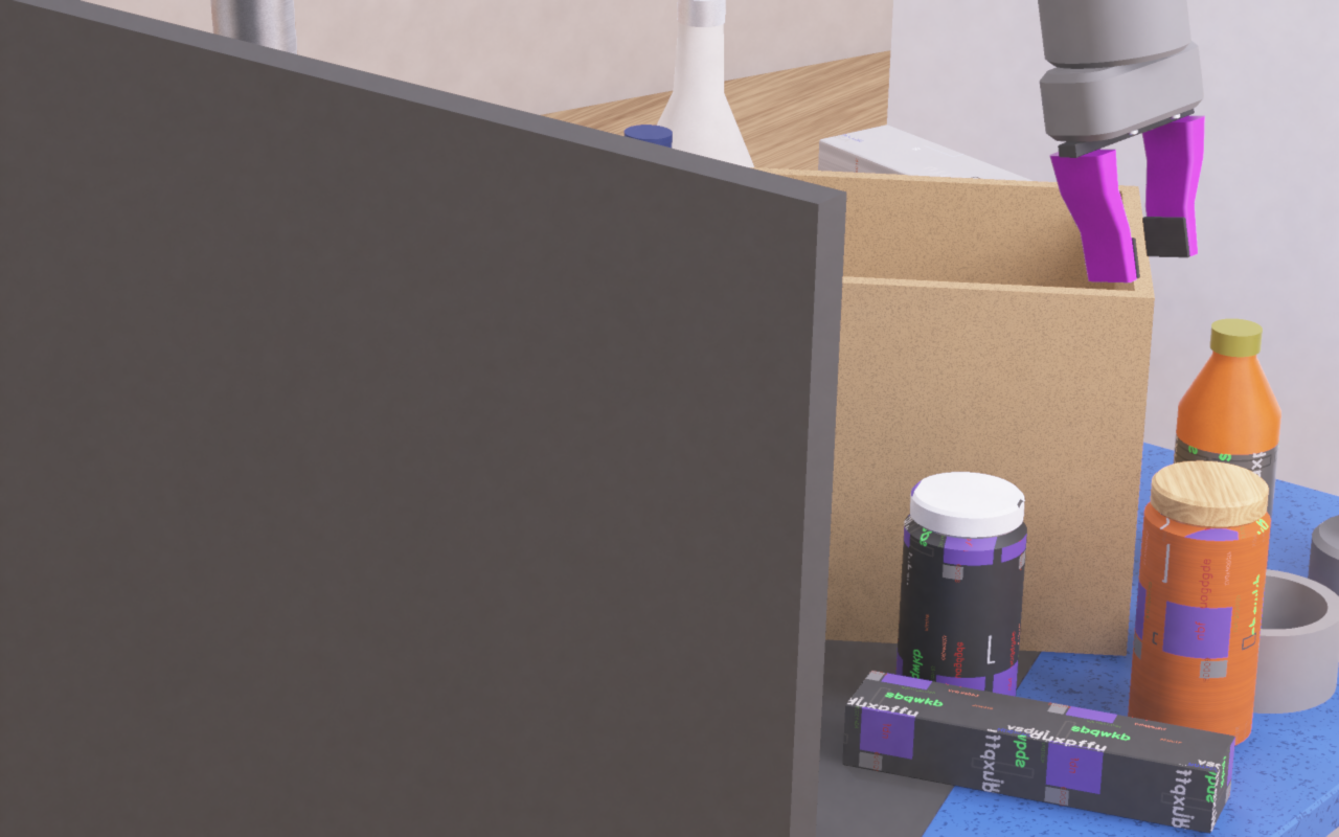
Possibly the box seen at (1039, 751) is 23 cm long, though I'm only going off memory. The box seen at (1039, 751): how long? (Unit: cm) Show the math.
Distance from the camera ~ 211.7 cm
Edges: (845, 716), (1230, 786)
Apparent size = sqrt((1230 - 845)**2 + (786 - 716)**2) = 391 px
Focal length ~ 3960 px
Real size = distance from the camera * apparent size / focal length = 211.7 * 391 / 3960 = 20.9 cm
